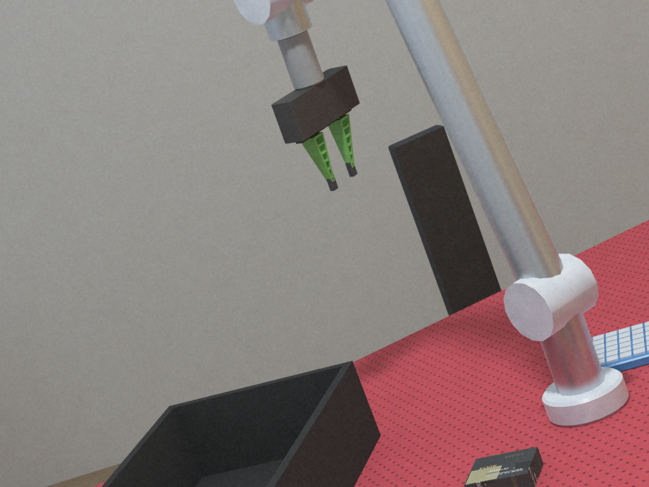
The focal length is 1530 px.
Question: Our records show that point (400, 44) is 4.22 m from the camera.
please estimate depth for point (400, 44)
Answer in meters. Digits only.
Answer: 4.22

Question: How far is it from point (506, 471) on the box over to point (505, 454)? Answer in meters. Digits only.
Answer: 0.05

